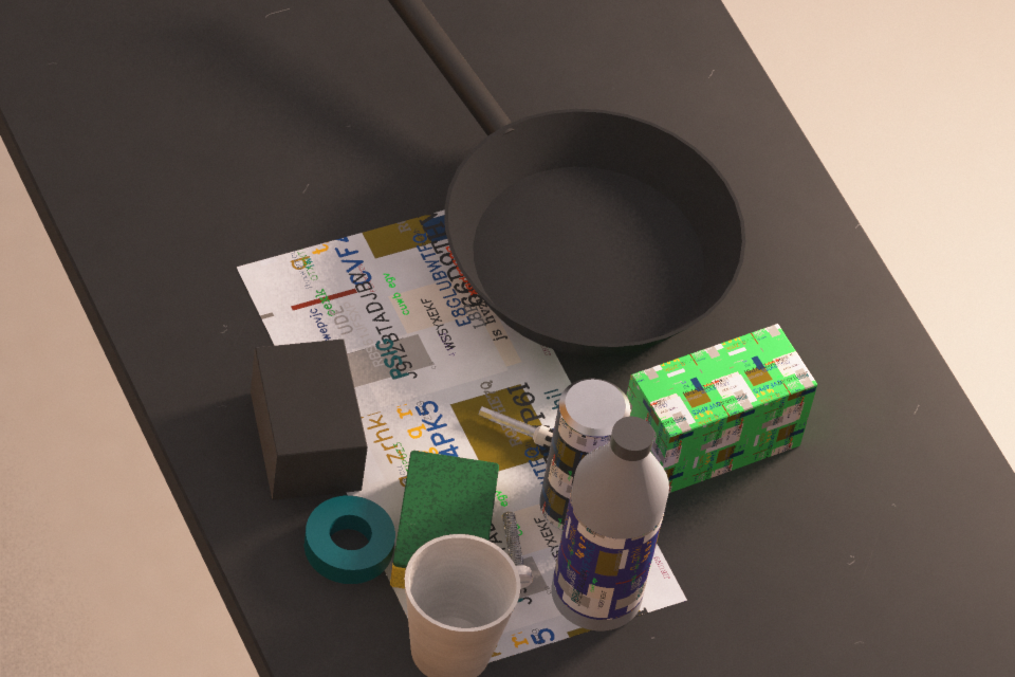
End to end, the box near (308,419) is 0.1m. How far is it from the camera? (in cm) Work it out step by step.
True size ≈ 10.0 cm, as given
Edge pixels: (293, 344), (324, 494)
Size in the image = √((324 - 293)² + (494 - 344)²) = 153 px
Focal length ≈ 4000 px
Distance = focal length × true size / size in the image = 4000 × 10.0 / 153 = 261.4 cm
